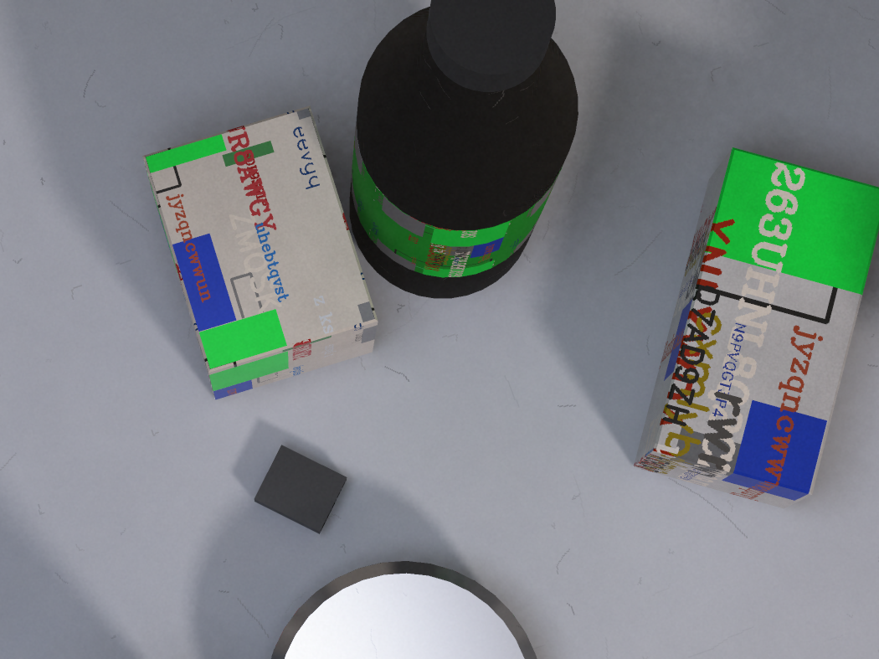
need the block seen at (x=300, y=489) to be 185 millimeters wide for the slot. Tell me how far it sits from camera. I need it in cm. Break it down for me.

Real span: about 2.3 cm
Edges: (267, 472), (332, 505)
Apparent span = sqrt((332 - 267)^2 + (505 - 472)^2) = 73 px
Focal length: about 2620 px
Depth = focal length * real span / apparent span = 2620 * 2.3 / 73 = 82.5 cm
